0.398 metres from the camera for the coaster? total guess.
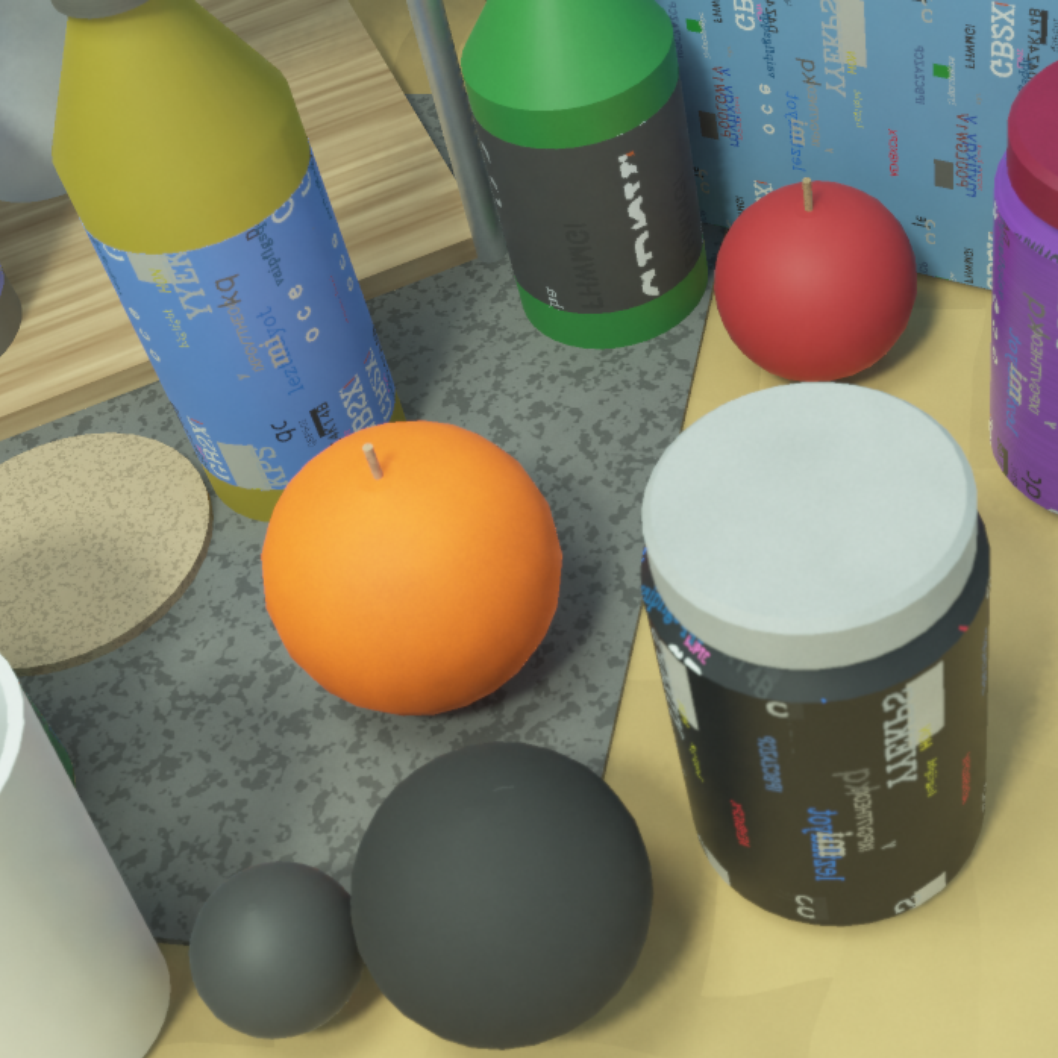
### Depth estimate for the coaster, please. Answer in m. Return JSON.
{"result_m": 0.508}

